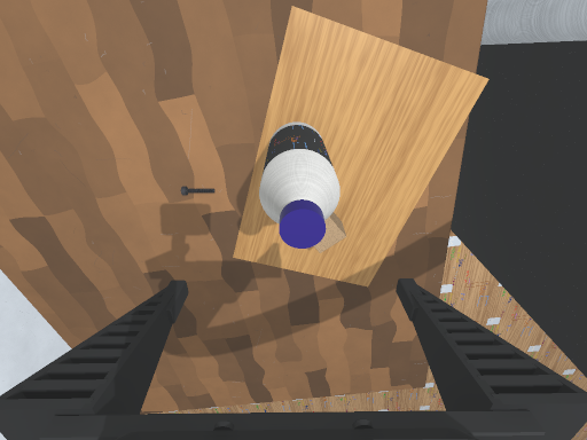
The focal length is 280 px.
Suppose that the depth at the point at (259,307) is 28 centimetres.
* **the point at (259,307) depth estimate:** 28 centimetres
